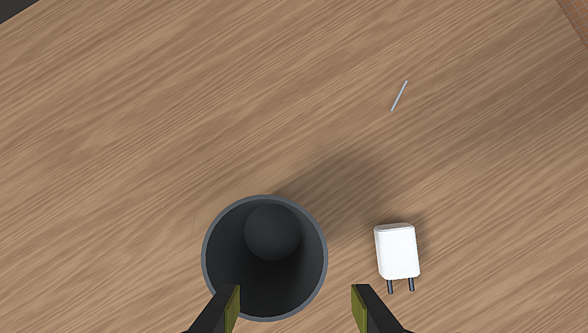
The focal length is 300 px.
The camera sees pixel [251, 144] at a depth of 275 millimetres.
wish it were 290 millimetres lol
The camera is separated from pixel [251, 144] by 275 millimetres.
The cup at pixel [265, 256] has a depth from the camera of 271 millimetres.
